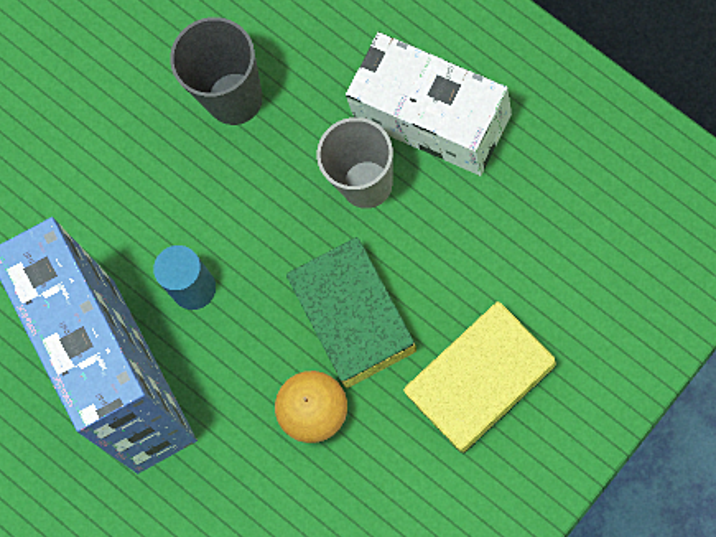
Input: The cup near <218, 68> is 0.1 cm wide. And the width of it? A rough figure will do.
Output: About 0.1 m, going by the photo. Is 0.1 cm a typo?
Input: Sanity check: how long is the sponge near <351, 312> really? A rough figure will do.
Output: I make the sponge near <351, 312> about 0.1 m.
